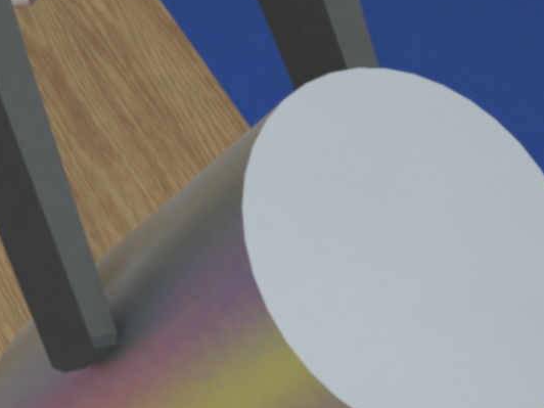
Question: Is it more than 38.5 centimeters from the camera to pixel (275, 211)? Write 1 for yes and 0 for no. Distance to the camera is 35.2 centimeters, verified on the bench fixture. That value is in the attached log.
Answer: 0

